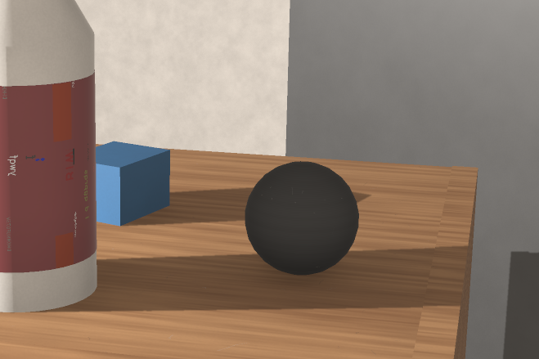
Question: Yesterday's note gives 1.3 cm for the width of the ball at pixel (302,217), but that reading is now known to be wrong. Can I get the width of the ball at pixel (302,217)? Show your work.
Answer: Depth ≈ 49.1 cm
Edges: (261, 178), (341, 258)
Apparent size = √((341 − 261)² + (258 − 178)²) = 113 px
Focal length ≈ 1290 px
Actual size = depth × apparent size / focal length = 49.1 × 113 / 1290 = 4.3 cm
